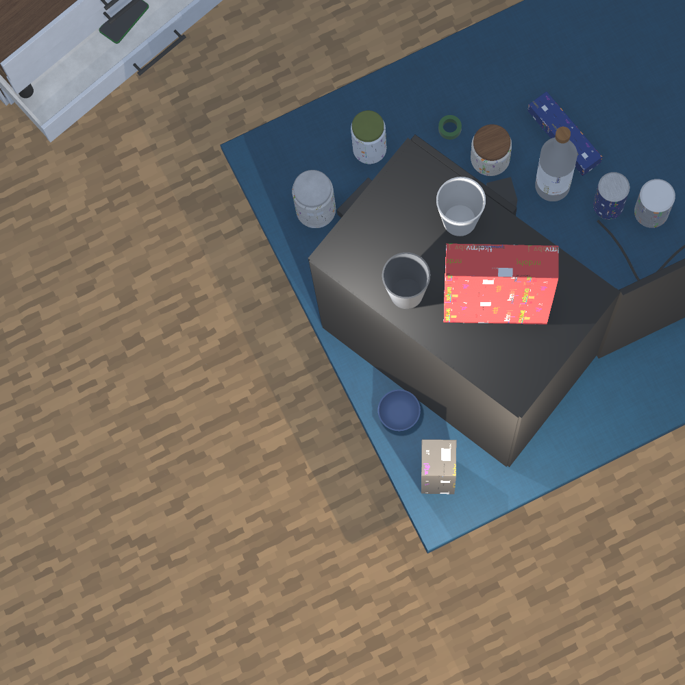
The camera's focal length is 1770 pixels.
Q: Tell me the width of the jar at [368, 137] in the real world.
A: Edge to edge, the jar at [368, 137] spans 0.07 meters.
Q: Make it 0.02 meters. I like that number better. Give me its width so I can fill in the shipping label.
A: The jar at [368, 137] has a width of 0.07 meters.
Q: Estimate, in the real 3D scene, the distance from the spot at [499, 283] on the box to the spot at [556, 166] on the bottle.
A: From the spot at [499, 283] on the box to the spot at [556, 166] on the bottle it is 0.69 meters.
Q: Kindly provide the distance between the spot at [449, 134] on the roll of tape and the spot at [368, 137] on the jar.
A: The straight-line distance between the spot at [449, 134] on the roll of tape and the spot at [368, 137] on the jar is 0.22 meters.
